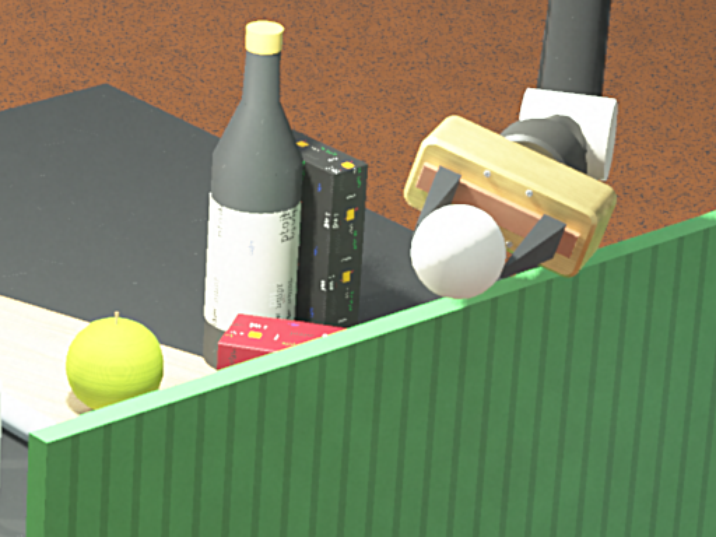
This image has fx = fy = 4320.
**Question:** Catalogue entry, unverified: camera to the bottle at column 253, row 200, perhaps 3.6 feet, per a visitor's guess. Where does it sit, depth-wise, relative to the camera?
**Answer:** Roughly 11.8 feet from the viewpoint.

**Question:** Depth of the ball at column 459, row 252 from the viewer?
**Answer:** Estimated at 10 feet.

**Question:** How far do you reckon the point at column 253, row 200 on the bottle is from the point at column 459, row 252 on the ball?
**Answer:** My estimate is 1.9 feet.

